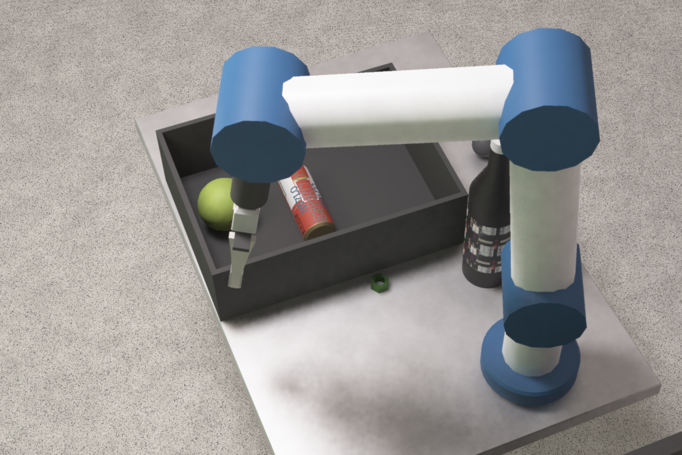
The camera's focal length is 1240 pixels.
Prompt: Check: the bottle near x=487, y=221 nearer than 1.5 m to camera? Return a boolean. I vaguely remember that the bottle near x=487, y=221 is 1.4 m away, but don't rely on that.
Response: false

